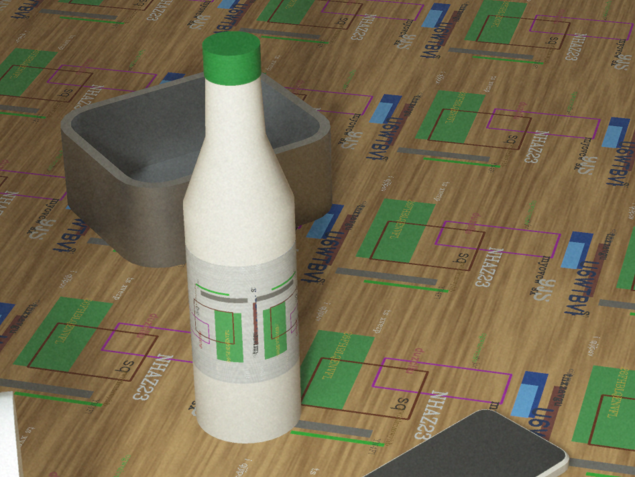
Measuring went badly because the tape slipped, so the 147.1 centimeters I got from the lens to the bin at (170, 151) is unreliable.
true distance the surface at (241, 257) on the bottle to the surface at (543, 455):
19.8 centimeters
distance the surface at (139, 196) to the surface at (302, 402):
19.1 centimeters
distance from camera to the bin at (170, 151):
147.5 centimeters
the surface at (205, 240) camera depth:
113.1 centimeters
